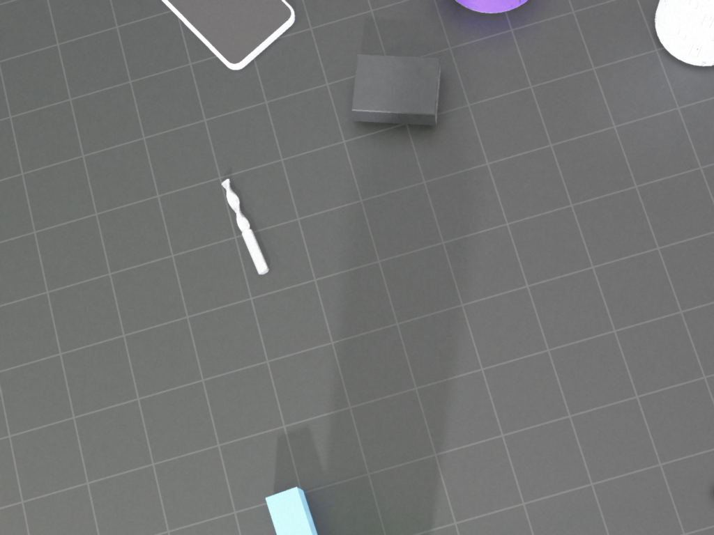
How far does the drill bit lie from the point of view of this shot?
927 millimeters.
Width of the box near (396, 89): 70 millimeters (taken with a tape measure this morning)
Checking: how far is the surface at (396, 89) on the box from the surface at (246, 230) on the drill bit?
172 millimeters.
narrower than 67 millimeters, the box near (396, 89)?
Nope.
